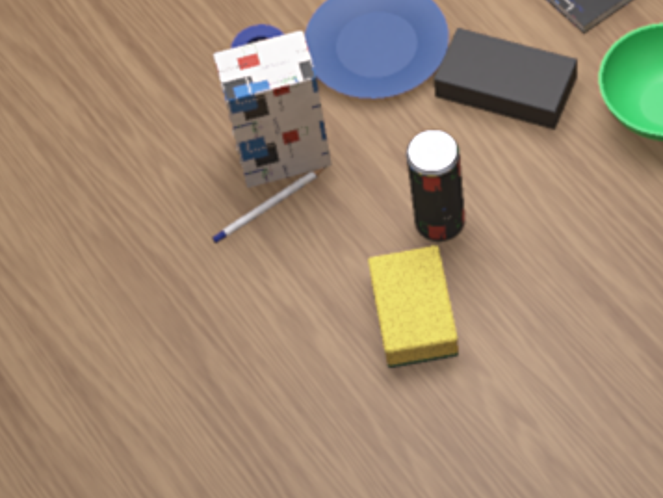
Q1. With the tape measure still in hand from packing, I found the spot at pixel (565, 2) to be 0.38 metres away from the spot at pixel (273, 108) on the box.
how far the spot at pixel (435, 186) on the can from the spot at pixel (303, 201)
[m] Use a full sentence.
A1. The Euclidean distance from the spot at pixel (435, 186) on the can to the spot at pixel (303, 201) measures 0.19 metres.

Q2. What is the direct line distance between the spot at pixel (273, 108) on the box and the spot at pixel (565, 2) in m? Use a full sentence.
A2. From the spot at pixel (273, 108) on the box to the spot at pixel (565, 2) it is 0.38 metres.

